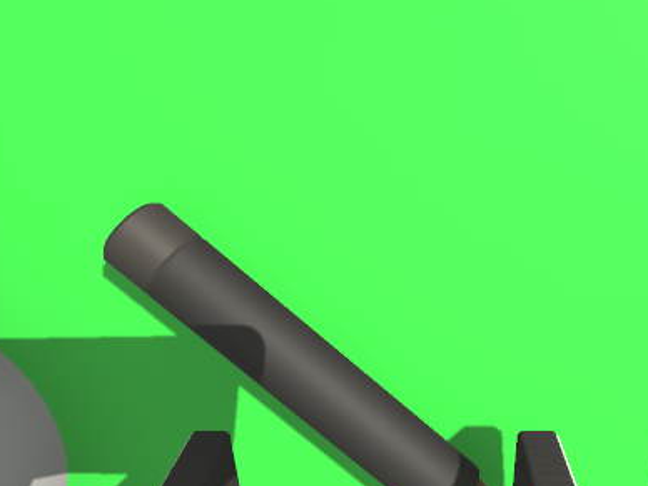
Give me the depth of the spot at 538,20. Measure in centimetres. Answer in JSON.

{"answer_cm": 10}

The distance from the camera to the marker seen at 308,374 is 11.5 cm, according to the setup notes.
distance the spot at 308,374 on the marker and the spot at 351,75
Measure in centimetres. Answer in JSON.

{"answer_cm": 6.4}

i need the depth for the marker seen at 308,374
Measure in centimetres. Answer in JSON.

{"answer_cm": 11.5}

